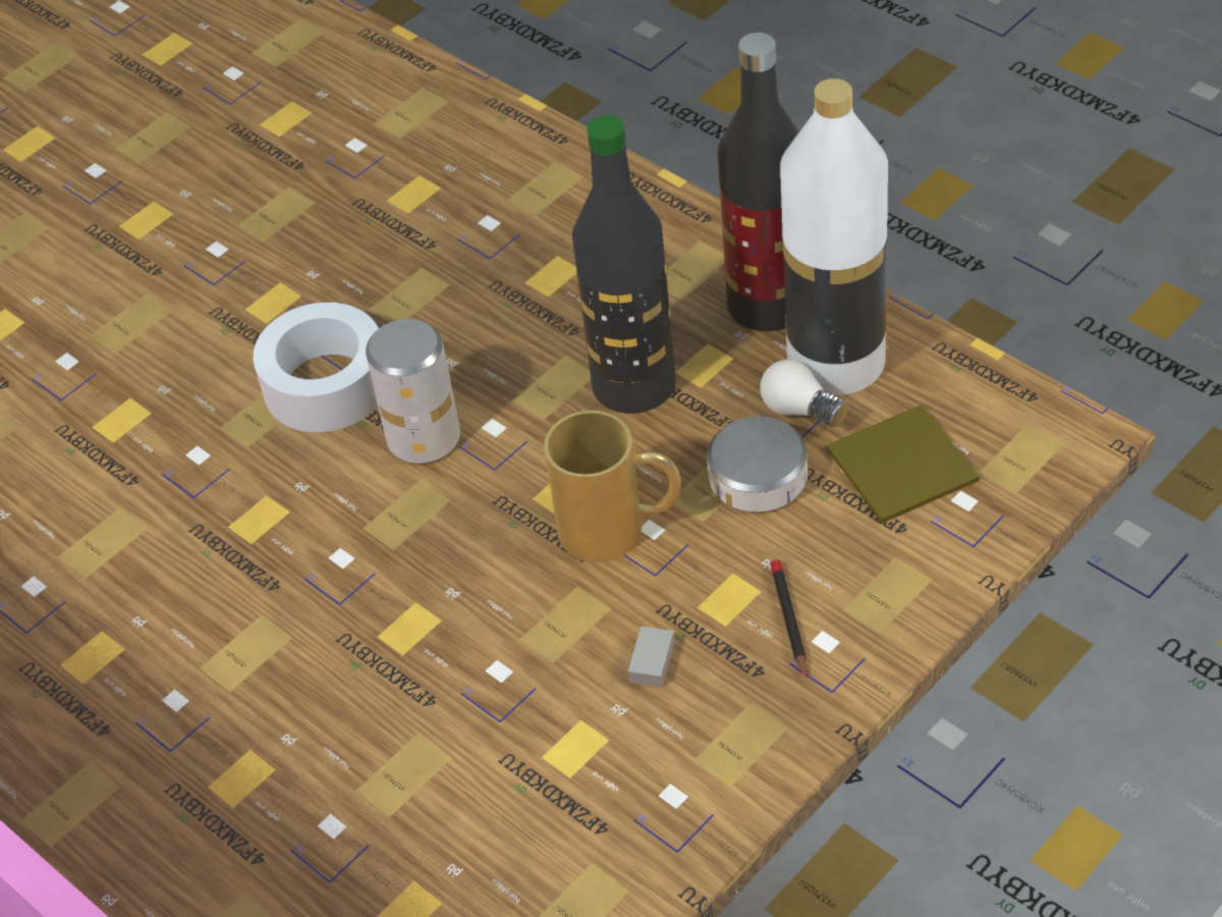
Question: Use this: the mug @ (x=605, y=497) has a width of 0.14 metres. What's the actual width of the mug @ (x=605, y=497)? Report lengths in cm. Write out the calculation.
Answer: True span = 14.0 cm (your figure)
There's nothing to calculate: the width is 14.0 cm.
